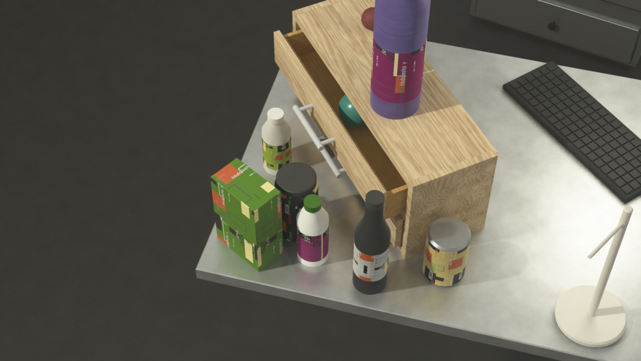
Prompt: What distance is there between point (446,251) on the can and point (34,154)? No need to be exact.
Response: Approximately 6 feet.

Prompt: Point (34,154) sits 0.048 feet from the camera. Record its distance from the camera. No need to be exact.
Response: That 0.048 feet doesn't fit this picture. I'd estimate 11 feet.

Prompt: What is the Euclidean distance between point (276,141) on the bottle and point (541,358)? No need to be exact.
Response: That's roughly 4 feet.

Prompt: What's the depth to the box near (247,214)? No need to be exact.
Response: Depth: 6 feet.

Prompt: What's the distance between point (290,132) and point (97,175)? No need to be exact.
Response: About 5 feet, straight-line.

